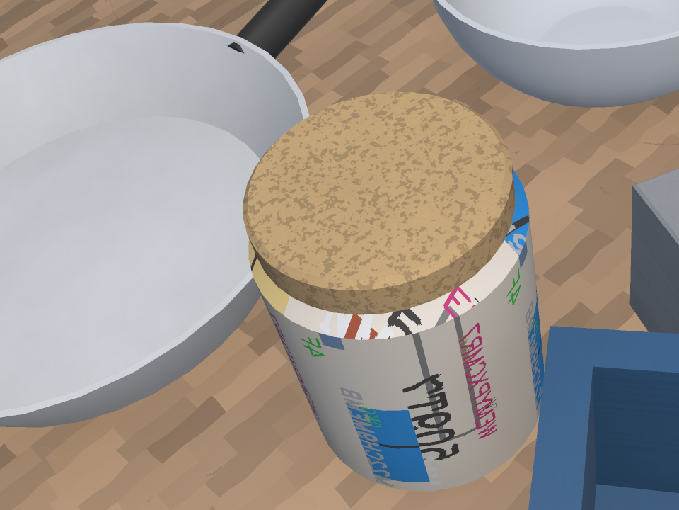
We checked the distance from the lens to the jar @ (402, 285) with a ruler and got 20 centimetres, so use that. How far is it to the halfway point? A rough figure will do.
Going by the figure you gave, it's 10 centimetres.
